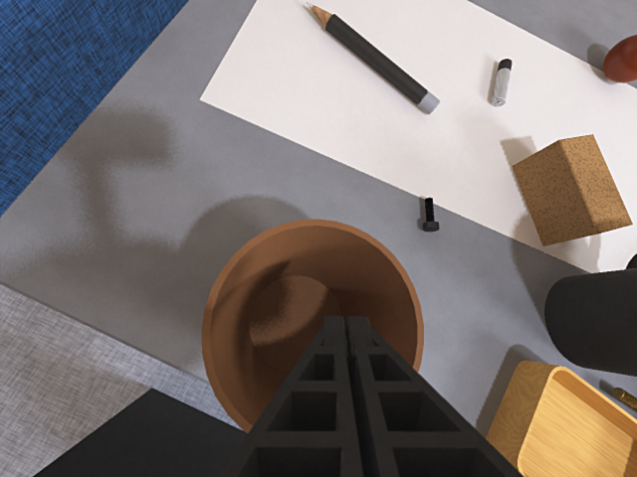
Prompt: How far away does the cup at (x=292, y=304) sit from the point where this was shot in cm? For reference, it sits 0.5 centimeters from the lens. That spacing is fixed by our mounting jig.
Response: It looks closer to 19.7 centimeters, so I'd double-check that 0.5 centimeters.

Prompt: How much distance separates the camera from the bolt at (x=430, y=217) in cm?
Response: 22.6 centimeters

